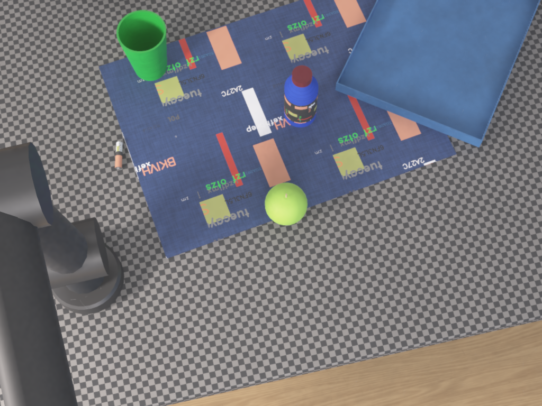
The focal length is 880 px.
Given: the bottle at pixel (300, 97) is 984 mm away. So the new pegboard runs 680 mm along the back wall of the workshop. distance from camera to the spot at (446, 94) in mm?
Approximately 1061 mm.
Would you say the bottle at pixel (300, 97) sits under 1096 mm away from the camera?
Yes.
